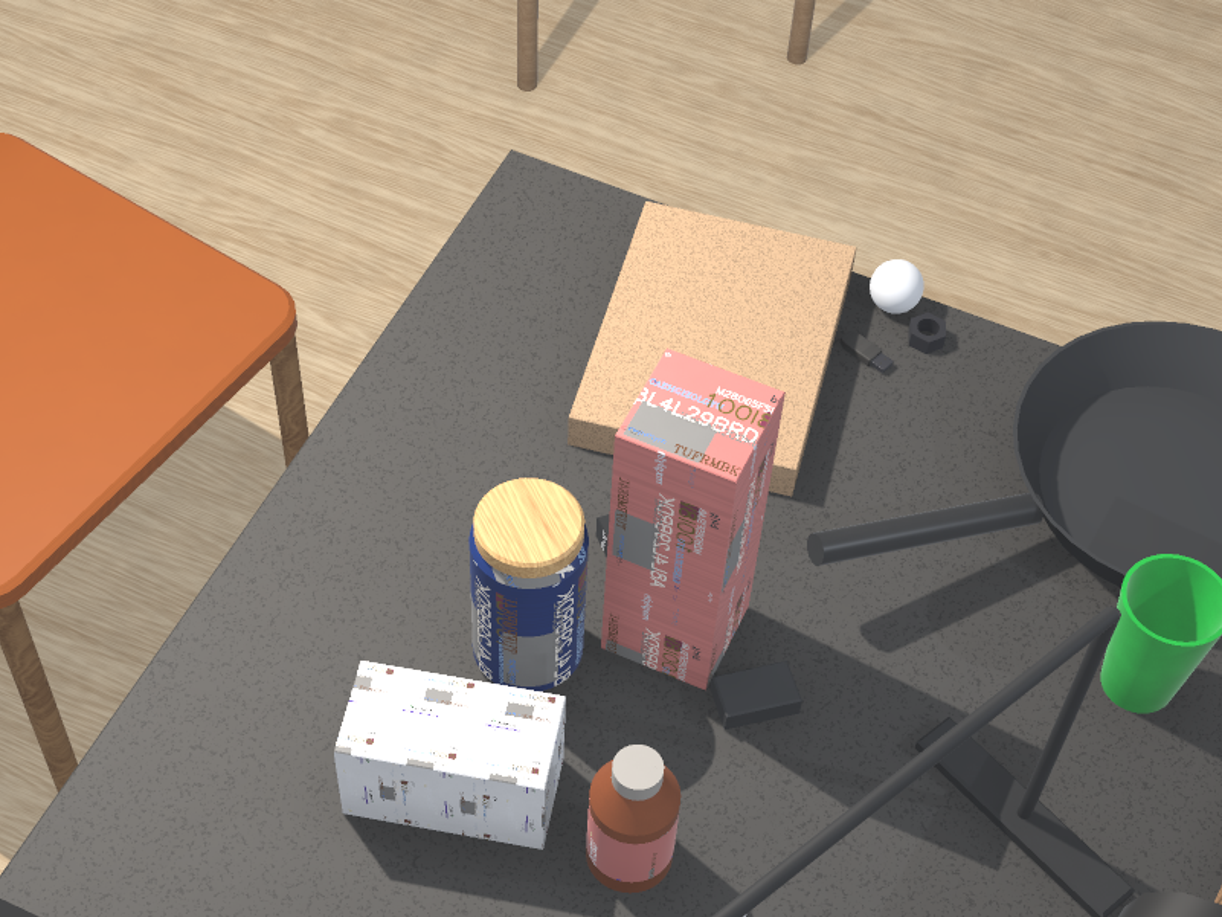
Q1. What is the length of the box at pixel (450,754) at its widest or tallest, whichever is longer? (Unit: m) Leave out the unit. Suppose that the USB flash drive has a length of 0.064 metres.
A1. 0.134

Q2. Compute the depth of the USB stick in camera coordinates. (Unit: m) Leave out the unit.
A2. 1.486

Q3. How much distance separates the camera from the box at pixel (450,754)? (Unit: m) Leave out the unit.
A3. 1.205

